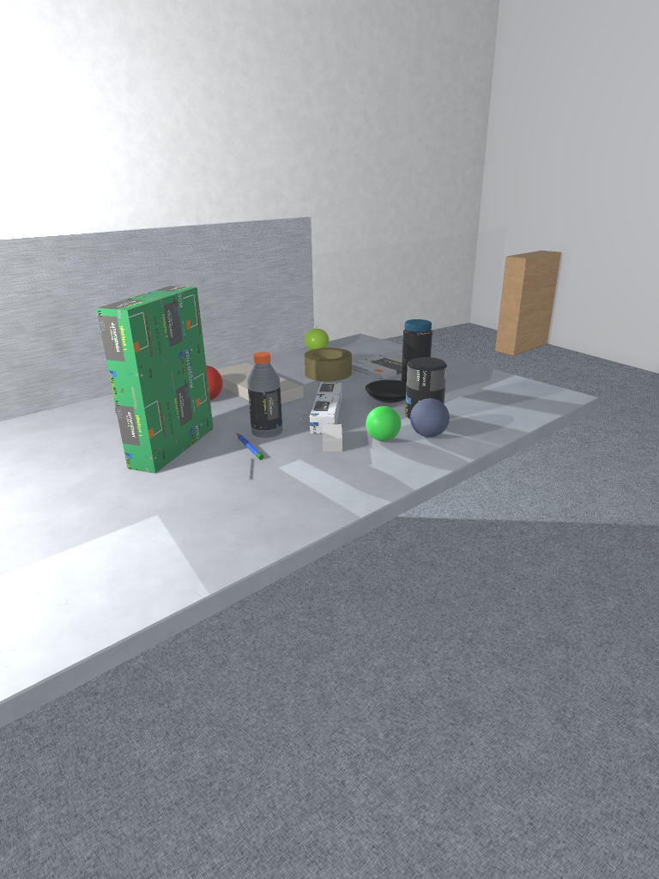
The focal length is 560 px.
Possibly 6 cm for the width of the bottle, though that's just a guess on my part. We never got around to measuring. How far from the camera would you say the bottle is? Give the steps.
Actual span: about 5.5 cm
Endpoints: (249, 396), (280, 393)
Span in the image = sqrt((280 - 249)^2 + (396 - 393)^2) = 31 px
Distance = focal length * actual span / span in the image = 560 * 5.5 / 31 = 99.4 cm
